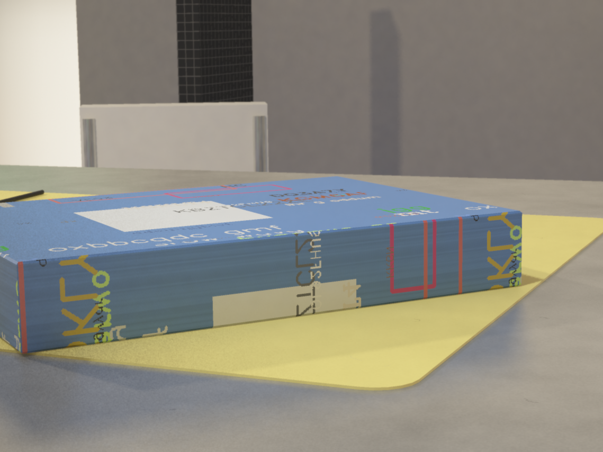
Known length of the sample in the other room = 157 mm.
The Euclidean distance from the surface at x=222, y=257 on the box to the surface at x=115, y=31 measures 5745 mm.
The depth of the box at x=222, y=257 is 468 mm.
